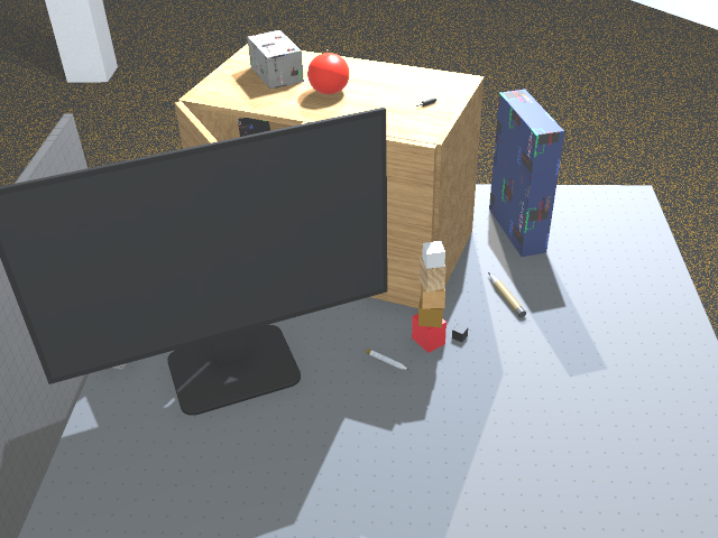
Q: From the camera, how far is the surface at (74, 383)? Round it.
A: approx. 1.9 m
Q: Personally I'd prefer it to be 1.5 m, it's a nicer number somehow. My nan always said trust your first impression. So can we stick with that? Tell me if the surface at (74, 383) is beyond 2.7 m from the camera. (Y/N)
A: N
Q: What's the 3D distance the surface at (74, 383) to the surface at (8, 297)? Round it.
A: approx. 0.4 m
